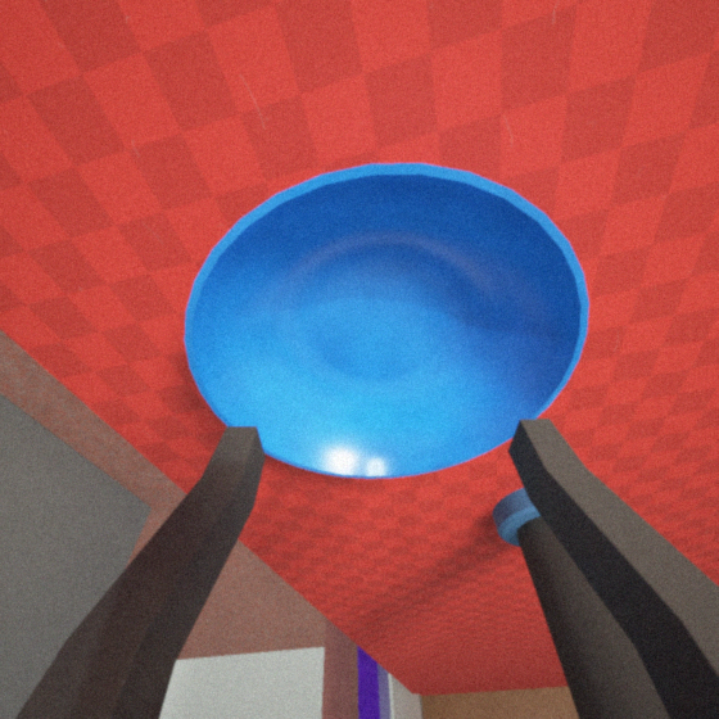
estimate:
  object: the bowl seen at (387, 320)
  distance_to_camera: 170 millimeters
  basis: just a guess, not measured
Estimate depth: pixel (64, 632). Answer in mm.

Approx. 1259 millimeters

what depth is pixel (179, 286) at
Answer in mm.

Approx. 170 millimeters

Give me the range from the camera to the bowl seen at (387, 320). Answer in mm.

Approx. 181 millimeters

